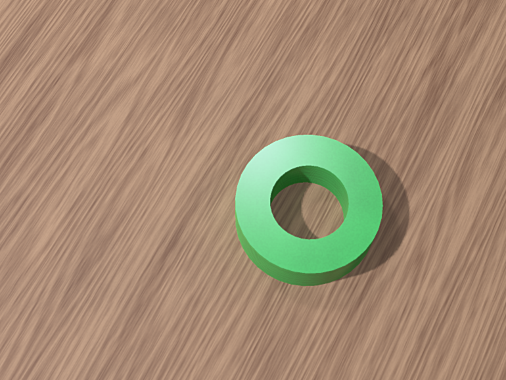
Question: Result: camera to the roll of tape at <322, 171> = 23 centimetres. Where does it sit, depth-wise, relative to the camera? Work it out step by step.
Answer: Depth ≈ 23.0 cm (your figure)
No estimate is needed, so the answer is 23.0 cm.
